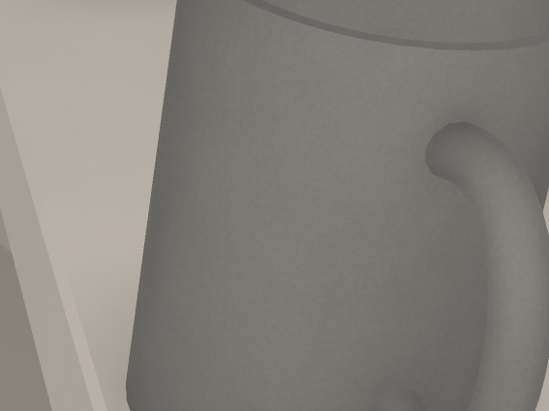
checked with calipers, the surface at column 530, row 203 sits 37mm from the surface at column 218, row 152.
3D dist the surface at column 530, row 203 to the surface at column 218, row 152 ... 37mm
